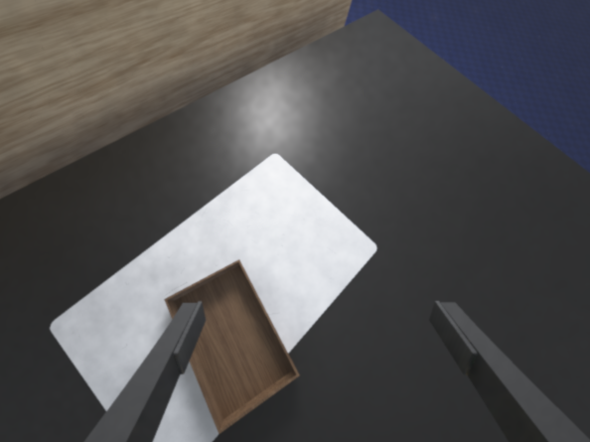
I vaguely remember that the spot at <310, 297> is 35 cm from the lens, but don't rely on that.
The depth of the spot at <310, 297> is 39 cm.
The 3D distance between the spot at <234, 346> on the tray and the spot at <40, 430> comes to 24.6 cm.
